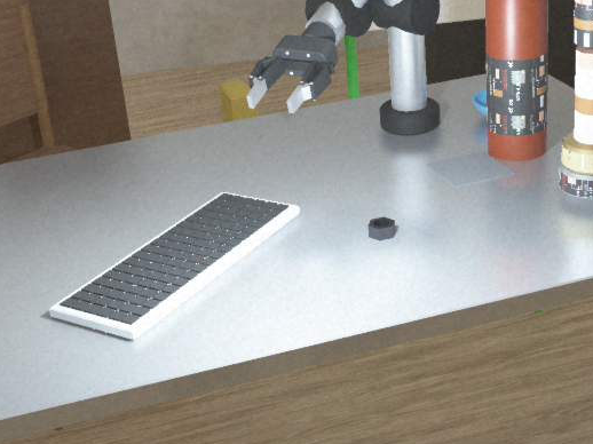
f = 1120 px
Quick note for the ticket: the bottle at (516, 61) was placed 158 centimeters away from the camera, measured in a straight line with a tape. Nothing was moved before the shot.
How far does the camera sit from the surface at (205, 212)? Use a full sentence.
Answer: The camera is separated from the surface at (205, 212) by 154 centimeters.
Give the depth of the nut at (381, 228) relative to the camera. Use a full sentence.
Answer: Along the camera's viewing axis, the nut at (381, 228) is 145 centimeters out.
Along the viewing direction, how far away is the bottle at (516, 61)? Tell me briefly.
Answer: The bottle at (516, 61) is at a depth of 158 centimeters.
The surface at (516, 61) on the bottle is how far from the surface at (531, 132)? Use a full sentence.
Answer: The segment joining the surface at (516, 61) on the bottle and the surface at (531, 132) has a length of 11 centimeters.
